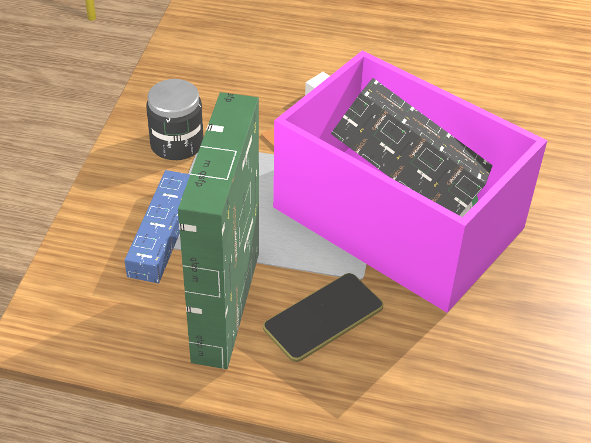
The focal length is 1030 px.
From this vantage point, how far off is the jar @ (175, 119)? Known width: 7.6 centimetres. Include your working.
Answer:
Real size = 7.6 cm, as given
Edge pixels: (148, 121), (201, 117)
Size in the image = √((201 − 148)² + (121 − 117)²) = 53 px
Depth = focal length × real size ÷ size in the image = 1030 × 7.6 ÷ 53 = 147.7 cm
